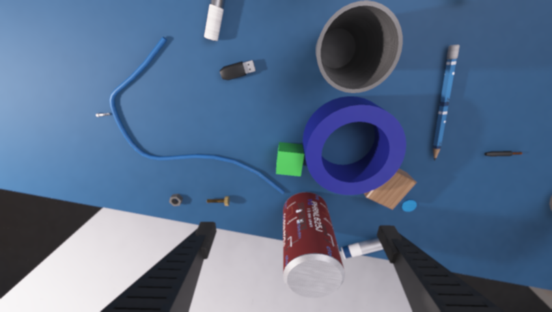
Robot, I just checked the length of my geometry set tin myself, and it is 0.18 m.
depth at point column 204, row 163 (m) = 0.337
